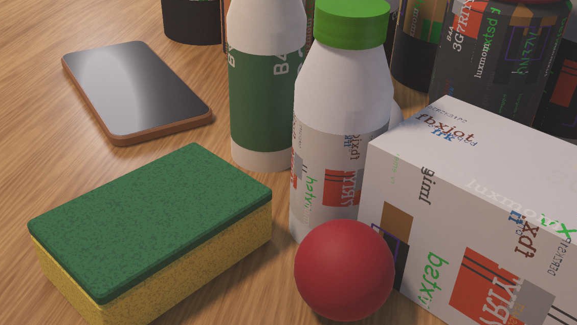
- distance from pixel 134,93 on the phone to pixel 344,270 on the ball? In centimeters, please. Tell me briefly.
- Just about 23.5 centimetres.
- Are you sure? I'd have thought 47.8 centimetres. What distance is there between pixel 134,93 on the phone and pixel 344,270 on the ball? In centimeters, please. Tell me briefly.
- That's roughly 23.5 centimetres.
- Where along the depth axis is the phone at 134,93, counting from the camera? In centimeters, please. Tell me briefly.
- I'd estimate 37.7 centimetres.
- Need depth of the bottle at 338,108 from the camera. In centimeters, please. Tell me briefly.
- That's 21.6 centimetres.
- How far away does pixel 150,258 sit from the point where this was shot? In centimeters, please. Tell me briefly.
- Somewhere near 21.3 centimetres.
